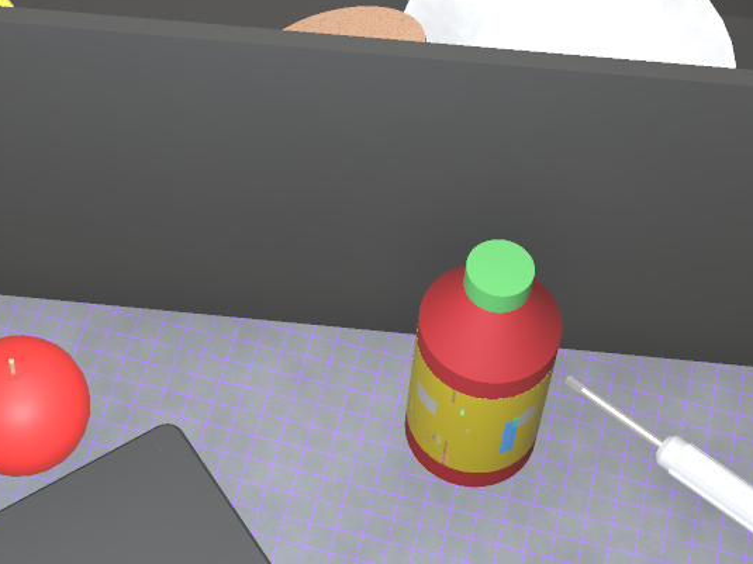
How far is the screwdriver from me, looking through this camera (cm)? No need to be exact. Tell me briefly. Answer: Relative to the camera, the screwdriver sits at a depth of 91 centimetres.
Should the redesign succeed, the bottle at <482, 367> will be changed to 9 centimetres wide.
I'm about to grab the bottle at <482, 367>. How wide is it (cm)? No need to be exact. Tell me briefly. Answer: The width of the bottle at <482, 367> is 6 centimetres.
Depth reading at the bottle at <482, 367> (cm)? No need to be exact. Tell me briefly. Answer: The bottle at <482, 367> is at a depth of 84 centimetres.
